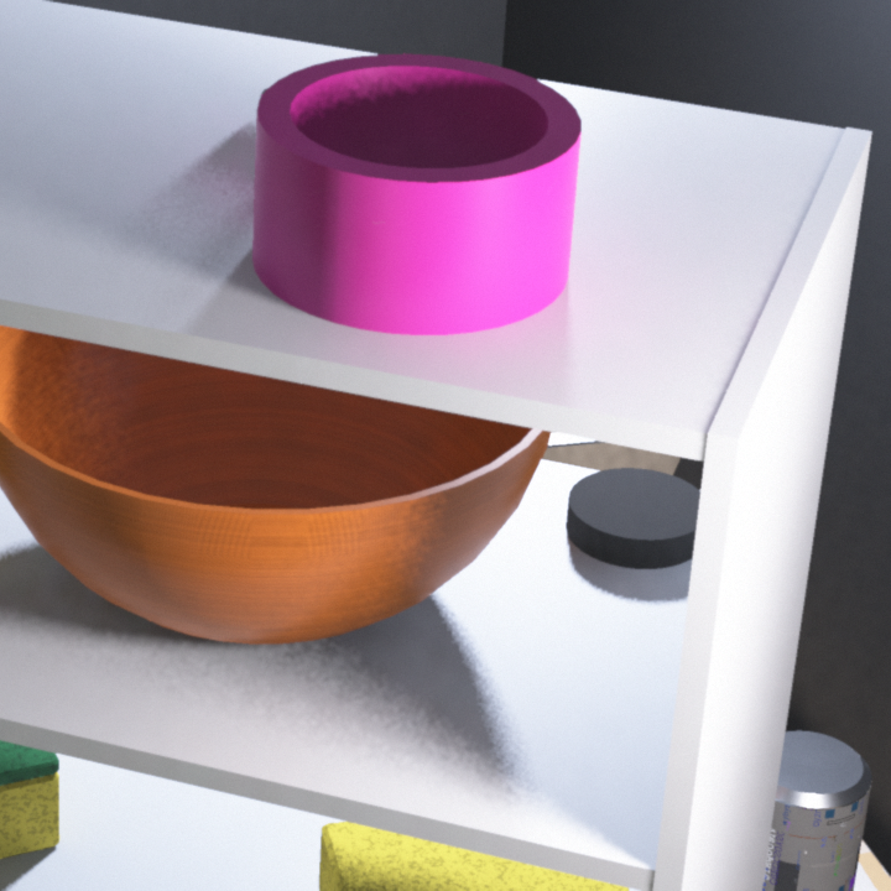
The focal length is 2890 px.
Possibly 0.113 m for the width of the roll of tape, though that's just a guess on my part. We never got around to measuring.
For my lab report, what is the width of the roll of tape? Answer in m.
0.093 m
